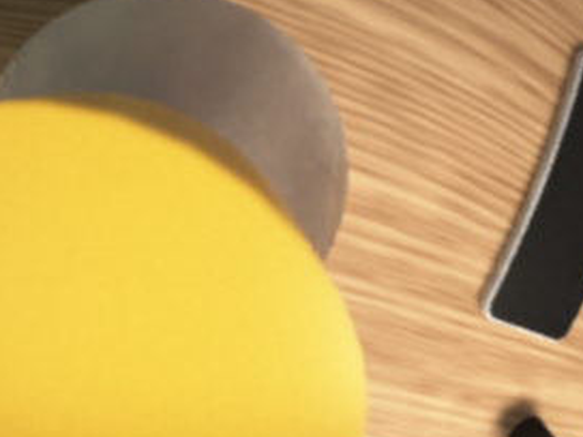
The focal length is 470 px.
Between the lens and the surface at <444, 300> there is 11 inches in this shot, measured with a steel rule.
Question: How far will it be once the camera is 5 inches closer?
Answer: 6 inches

